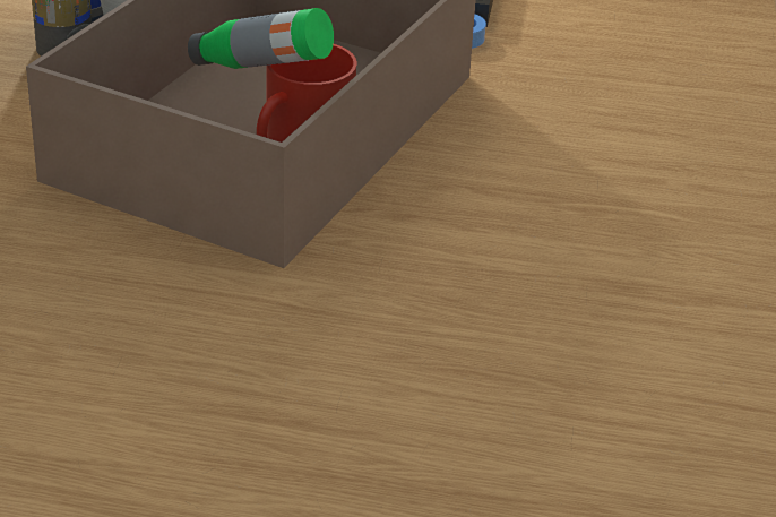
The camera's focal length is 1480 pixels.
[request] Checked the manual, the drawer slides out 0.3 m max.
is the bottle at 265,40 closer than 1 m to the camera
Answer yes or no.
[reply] no
